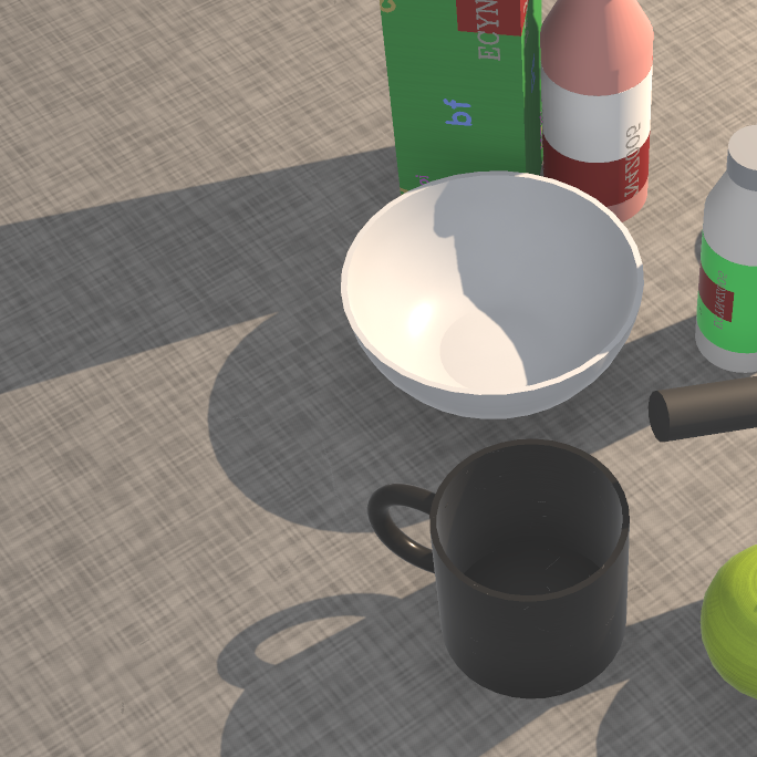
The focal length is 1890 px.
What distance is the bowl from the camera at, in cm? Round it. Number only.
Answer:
97
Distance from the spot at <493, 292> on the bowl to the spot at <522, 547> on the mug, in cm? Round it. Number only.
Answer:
16
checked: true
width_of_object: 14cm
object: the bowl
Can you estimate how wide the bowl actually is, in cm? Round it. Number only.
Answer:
14
